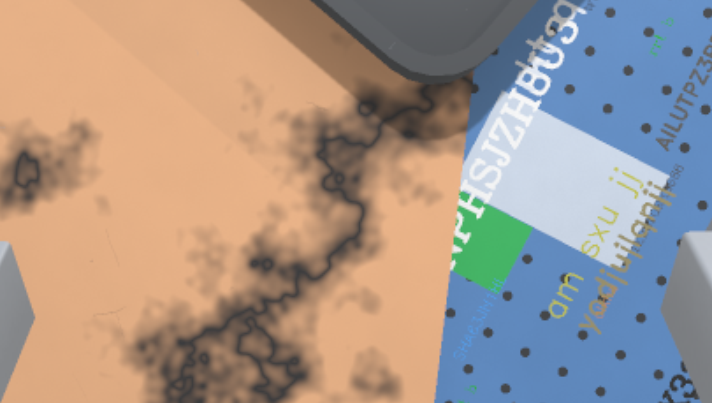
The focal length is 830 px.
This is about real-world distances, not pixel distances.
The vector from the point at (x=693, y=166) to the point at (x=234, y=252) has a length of 203 millimetres.
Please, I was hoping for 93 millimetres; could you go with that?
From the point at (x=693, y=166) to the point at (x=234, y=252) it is 203 millimetres.
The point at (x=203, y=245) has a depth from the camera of 367 millimetres.
